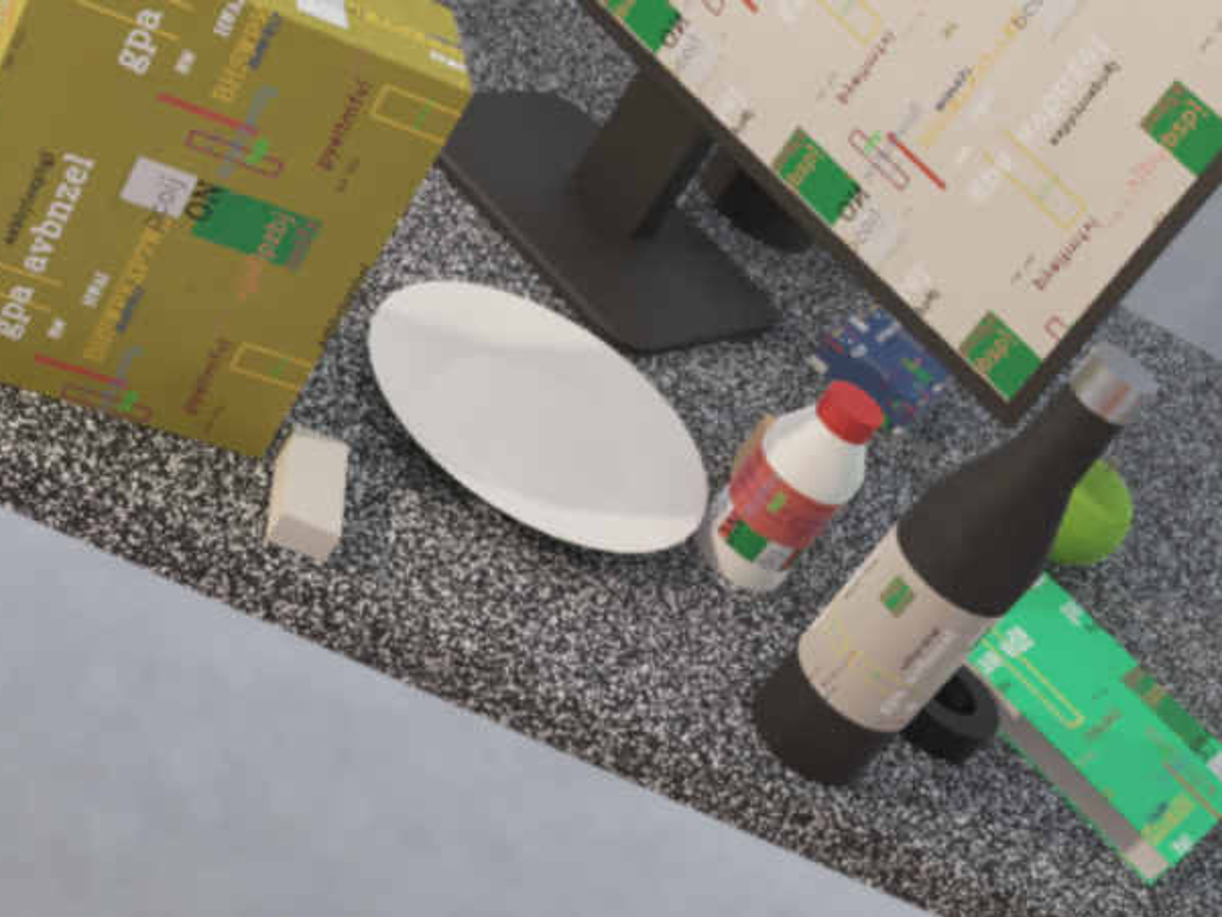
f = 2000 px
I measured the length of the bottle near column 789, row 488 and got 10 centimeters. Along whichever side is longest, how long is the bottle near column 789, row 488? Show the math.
Physical span = 10.0 cm (as stated)
So the length is 10.0 cm.
